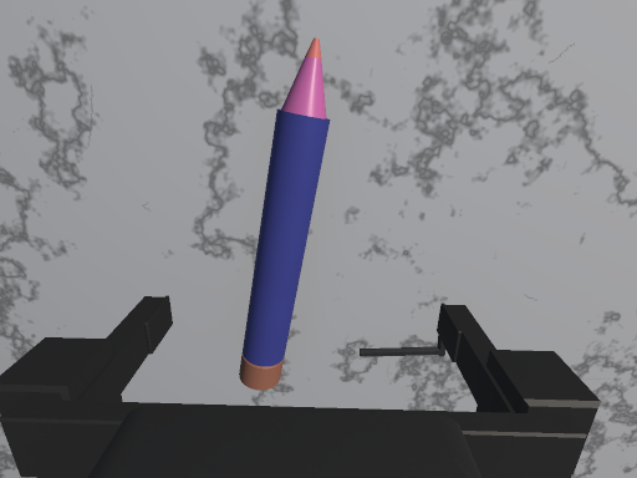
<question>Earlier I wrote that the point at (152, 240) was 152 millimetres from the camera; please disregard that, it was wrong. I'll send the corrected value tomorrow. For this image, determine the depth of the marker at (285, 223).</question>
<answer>118 millimetres.</answer>
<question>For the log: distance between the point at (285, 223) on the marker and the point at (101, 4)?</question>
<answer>88 millimetres.</answer>
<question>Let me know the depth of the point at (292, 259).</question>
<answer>124 millimetres.</answer>
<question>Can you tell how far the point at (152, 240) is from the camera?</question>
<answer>140 millimetres.</answer>
